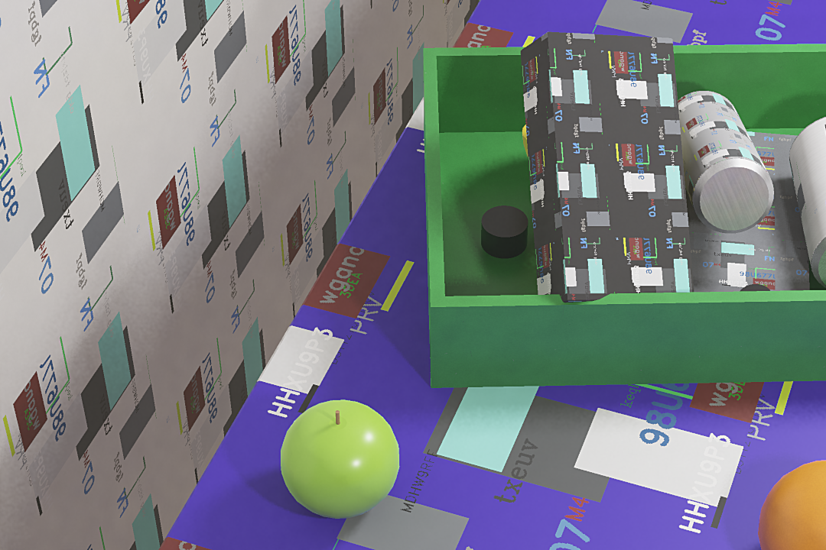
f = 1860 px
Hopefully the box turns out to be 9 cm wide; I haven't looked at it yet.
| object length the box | 16.7 cm |
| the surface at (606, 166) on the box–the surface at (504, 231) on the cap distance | 12.4 cm |
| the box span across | 9.9 cm |
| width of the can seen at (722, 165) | 5 cm |
